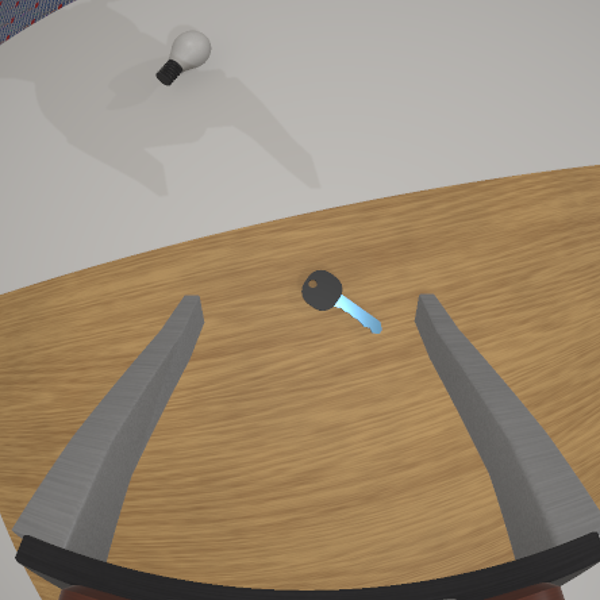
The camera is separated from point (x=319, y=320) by 6.9 inches.
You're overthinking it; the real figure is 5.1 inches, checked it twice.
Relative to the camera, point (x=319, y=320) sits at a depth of 5.1 inches.
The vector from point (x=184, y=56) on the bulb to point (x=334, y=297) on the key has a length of 4.7 inches.
